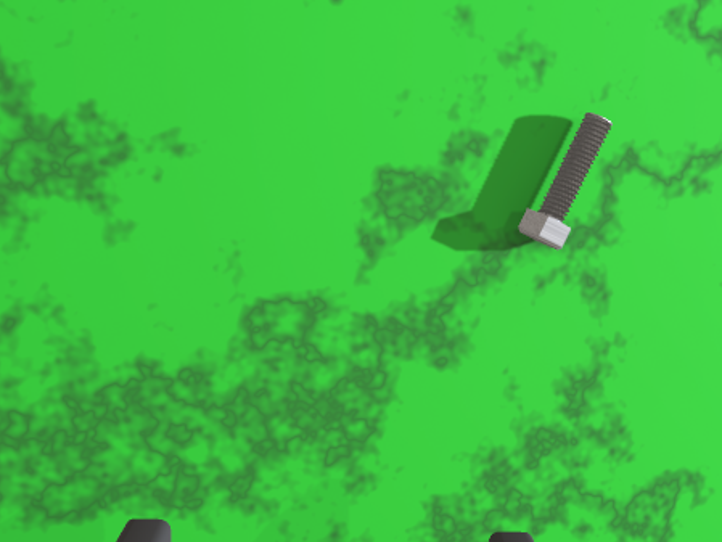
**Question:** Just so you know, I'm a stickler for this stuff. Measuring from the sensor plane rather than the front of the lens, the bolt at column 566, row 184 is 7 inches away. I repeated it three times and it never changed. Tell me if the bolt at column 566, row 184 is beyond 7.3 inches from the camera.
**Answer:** No.

